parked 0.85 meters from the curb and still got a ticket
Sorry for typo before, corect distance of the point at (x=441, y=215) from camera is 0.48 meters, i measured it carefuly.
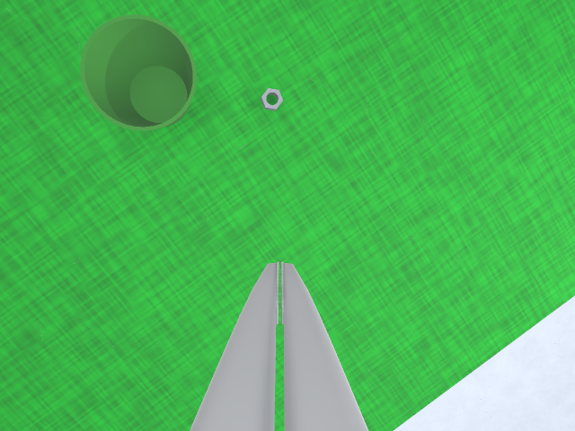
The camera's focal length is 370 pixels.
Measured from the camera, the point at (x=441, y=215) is 0.48 meters away.
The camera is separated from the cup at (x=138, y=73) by 0.399 meters.
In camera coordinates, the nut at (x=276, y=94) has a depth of 0.421 meters.
